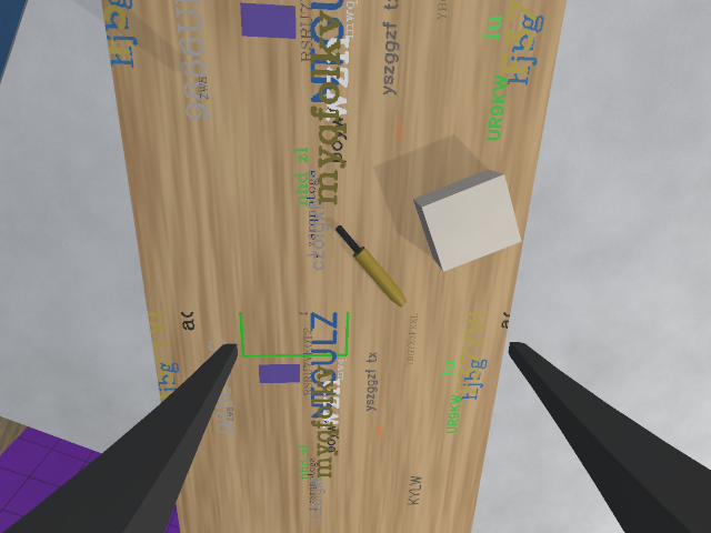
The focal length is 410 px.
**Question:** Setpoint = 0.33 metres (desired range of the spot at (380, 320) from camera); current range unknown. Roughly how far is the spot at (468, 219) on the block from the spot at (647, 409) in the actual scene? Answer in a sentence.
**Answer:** From the spot at (468, 219) on the block to the spot at (647, 409) it is 0.204 metres.

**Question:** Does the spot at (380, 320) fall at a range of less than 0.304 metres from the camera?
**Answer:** Yes.

